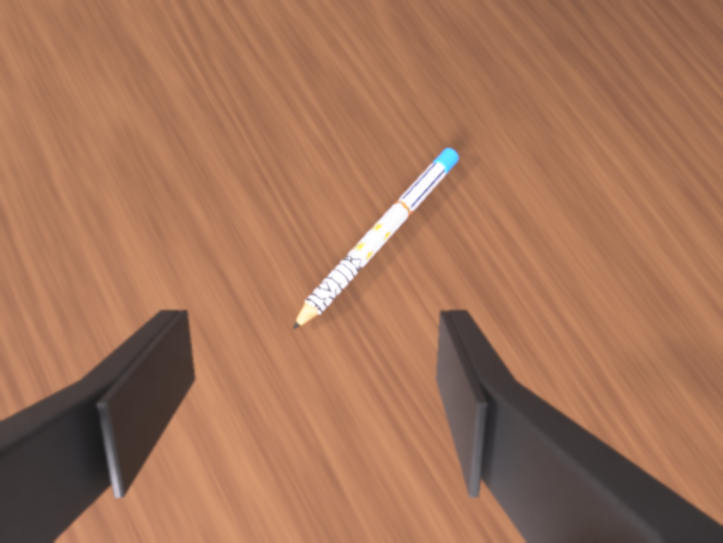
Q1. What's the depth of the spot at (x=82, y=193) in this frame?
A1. 8.8 inches

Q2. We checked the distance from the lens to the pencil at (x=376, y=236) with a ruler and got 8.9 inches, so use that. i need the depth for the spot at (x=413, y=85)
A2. 10.5 inches

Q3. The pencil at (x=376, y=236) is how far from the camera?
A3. 8.9 inches

